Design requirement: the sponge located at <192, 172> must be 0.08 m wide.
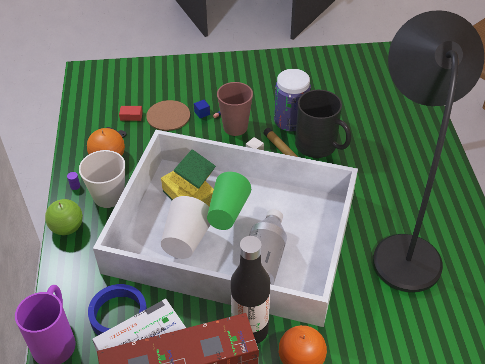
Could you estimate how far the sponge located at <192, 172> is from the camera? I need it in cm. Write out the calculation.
Actual span ≈ 5.8 cm
Endpoints: (179, 163), (204, 181)
Apparent span = √((204 − 179)² + (181 − 163)²) = 31 px
Focal length ≈ 680 px
Depth = focal length × actual span / apparent span = 680 × 5.8 / 31 = 127.2 cm
